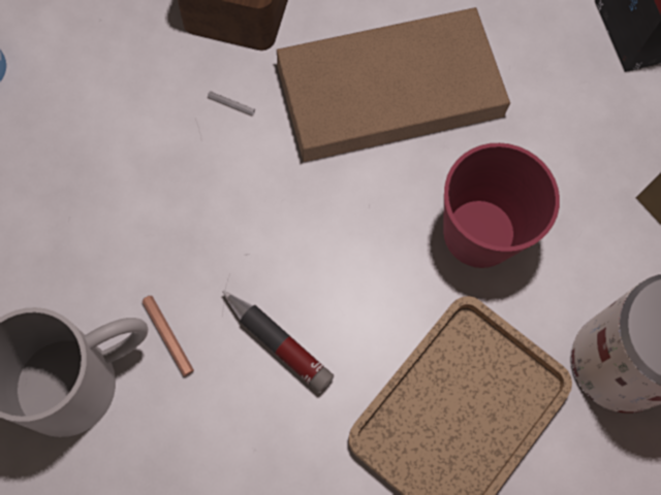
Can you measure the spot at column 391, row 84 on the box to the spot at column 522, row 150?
They're about 126 millimeters apart.
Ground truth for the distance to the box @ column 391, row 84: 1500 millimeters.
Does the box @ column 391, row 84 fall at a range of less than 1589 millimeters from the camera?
yes
